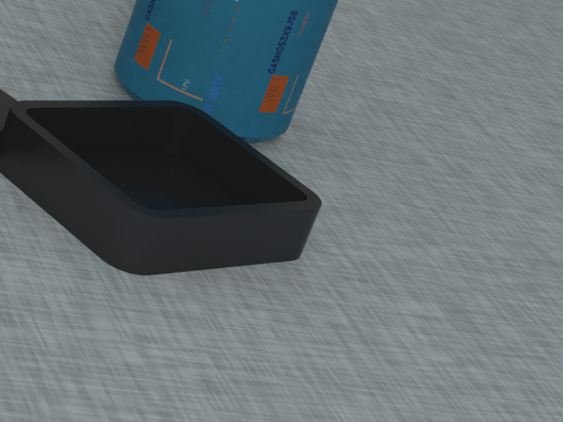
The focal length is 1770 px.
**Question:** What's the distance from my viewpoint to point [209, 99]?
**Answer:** 29 inches

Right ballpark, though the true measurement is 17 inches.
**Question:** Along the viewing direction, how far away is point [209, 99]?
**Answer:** 17 inches

